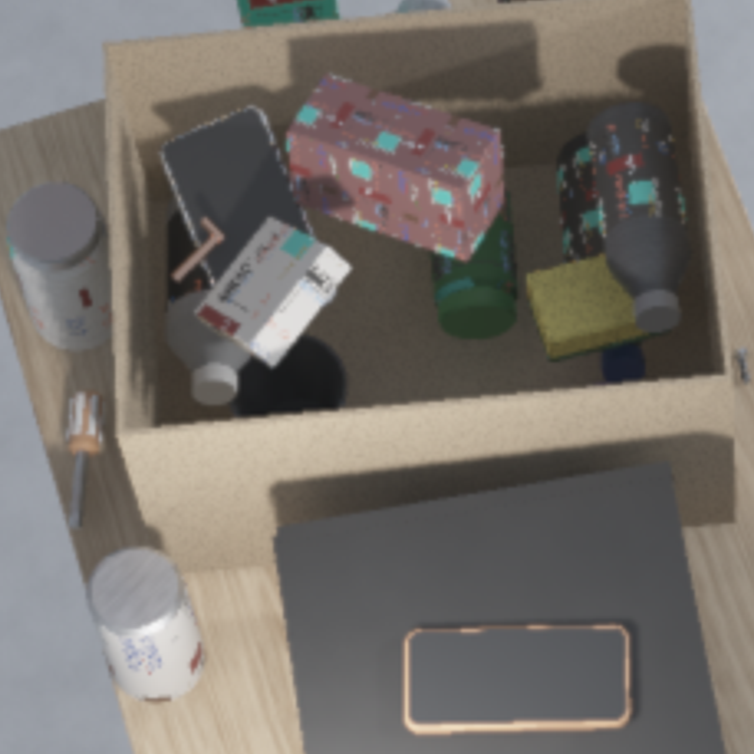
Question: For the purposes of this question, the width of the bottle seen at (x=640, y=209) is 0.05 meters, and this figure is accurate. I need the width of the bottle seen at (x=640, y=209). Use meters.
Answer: 0.05 meters

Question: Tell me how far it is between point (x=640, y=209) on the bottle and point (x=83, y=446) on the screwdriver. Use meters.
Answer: ~0.4 meters

